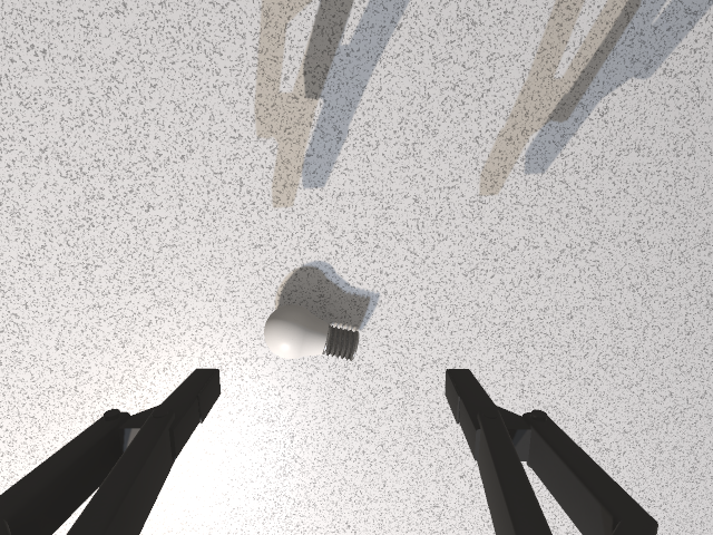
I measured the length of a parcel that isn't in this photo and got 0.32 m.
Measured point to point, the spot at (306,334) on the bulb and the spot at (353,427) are 0.08 m apart.
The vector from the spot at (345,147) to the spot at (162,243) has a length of 0.11 m.
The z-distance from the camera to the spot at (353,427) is 0.26 m.
